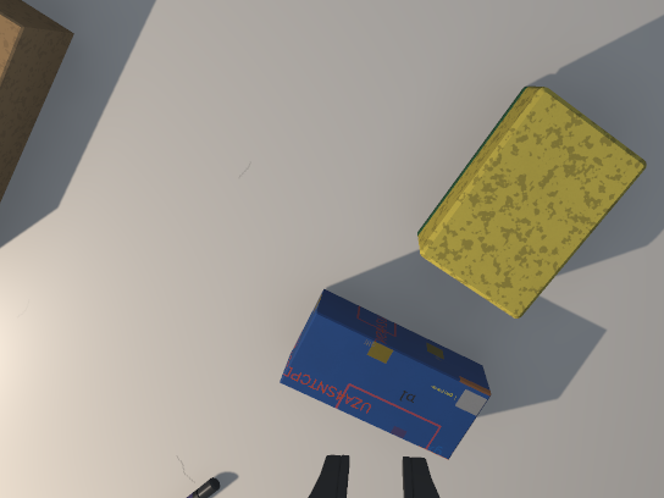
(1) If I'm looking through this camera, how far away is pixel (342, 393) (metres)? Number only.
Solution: 0.276
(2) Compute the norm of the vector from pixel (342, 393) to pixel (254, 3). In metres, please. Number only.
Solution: 0.186
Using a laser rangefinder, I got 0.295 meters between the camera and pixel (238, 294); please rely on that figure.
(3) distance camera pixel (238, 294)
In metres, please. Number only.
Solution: 0.295
